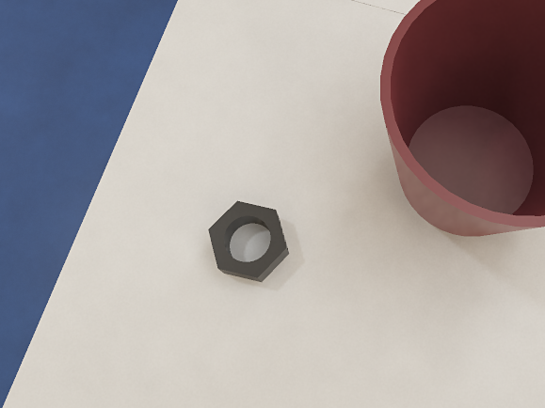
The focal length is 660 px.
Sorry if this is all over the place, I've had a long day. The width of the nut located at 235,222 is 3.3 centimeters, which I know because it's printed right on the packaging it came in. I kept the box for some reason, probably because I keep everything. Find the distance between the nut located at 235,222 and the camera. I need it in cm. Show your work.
Actual size = 3.3 cm (given)
Opposite edges: (214, 250), (282, 233)
Apparent size = sqrt((282 - 214)**2 + (250 - 233)**2) = 70 px
Distance from the camera = focal length * actual size / apparent size = 660 * 3.3 / 70 = 31.1 cm
